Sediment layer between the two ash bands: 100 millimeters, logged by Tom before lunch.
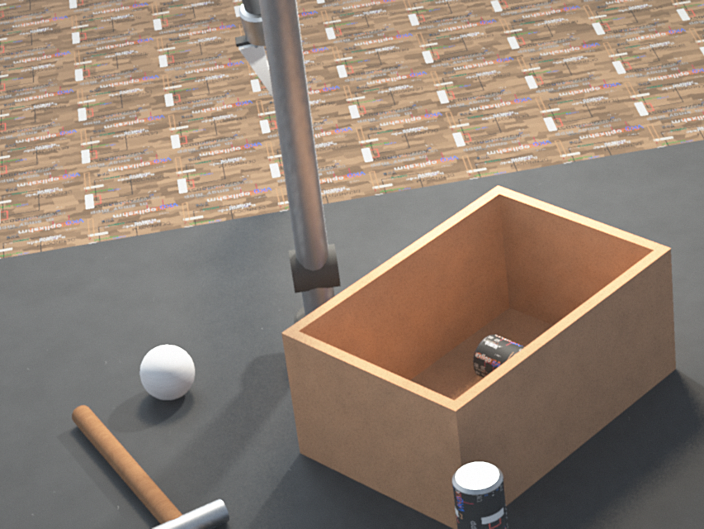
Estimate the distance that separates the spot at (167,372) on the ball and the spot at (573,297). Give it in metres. Roughly 0.5 m
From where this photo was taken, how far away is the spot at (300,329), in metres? Roughly 2.56 m
